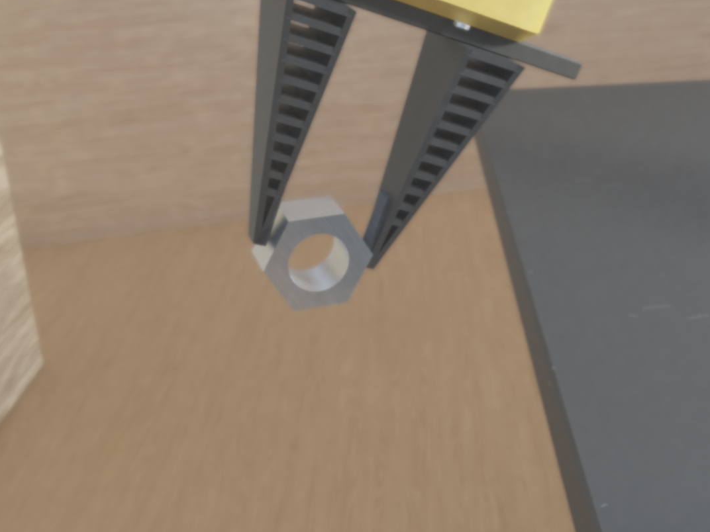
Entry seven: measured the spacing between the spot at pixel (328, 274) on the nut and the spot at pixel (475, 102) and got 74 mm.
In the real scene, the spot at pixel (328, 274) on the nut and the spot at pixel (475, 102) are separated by 74 mm, point to point.
